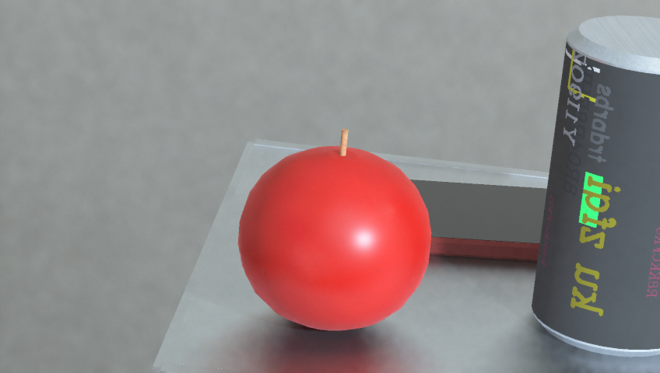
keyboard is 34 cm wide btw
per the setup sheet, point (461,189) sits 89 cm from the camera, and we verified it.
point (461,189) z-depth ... 89 cm
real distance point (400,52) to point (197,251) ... 48 cm
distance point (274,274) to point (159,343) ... 262 cm
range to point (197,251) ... 326 cm
